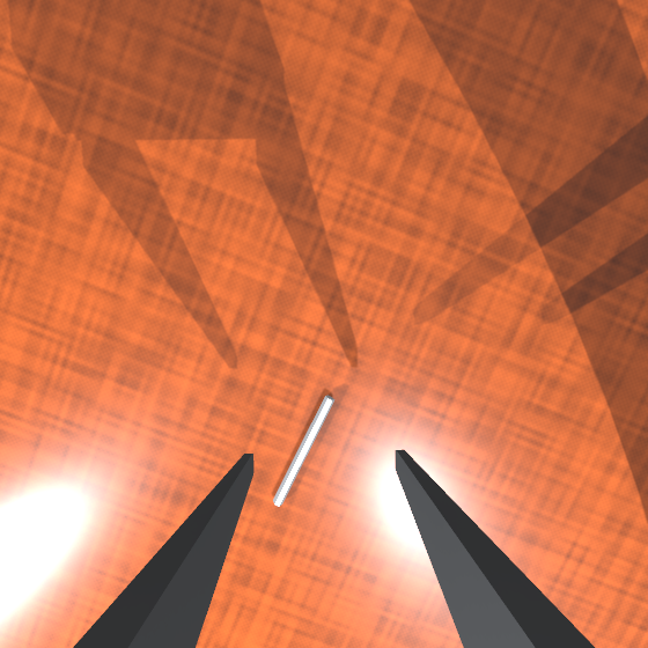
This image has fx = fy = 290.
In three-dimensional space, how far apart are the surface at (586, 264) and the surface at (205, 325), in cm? It comes to 21.8 cm.
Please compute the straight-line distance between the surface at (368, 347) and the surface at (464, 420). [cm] Roughly 7.1 cm in a straight line.
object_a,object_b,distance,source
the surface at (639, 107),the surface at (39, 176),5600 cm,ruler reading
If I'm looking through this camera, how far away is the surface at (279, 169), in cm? That's 15.7 cm.
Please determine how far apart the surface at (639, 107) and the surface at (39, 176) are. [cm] Roughly 32.7 cm. The 5600 cm figure must have the wrong number or unit.
